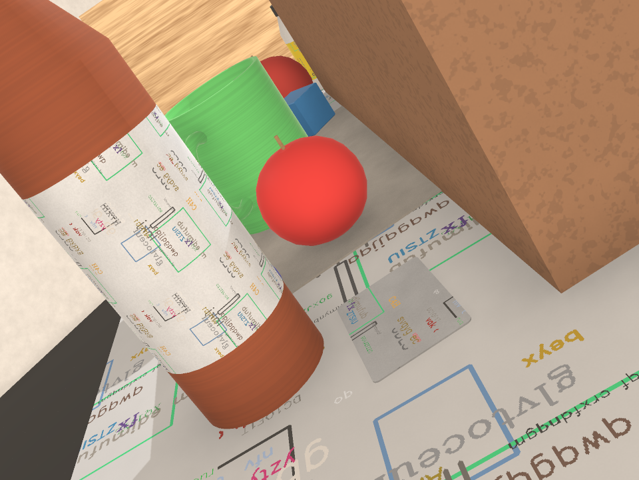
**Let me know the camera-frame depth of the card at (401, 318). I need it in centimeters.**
about 37.7 cm

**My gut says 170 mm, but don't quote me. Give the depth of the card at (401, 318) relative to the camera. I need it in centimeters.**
about 37.7 cm

